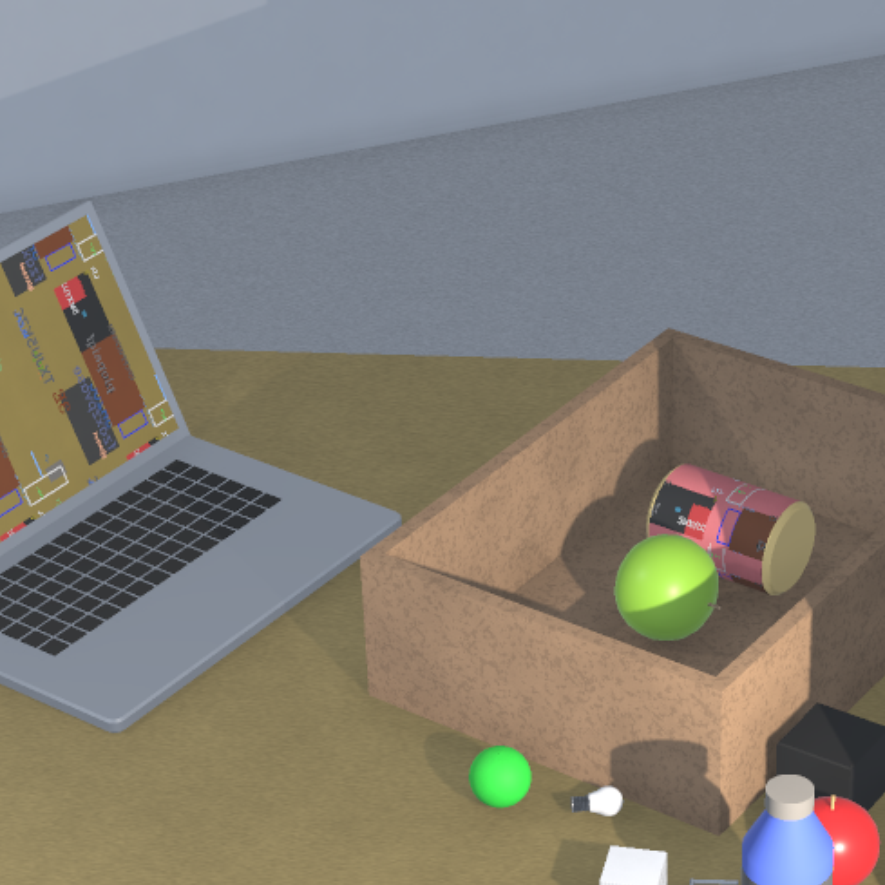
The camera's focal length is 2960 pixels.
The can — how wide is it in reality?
~0.07 m.
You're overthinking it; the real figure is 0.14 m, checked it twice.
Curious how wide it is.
0.14 m.
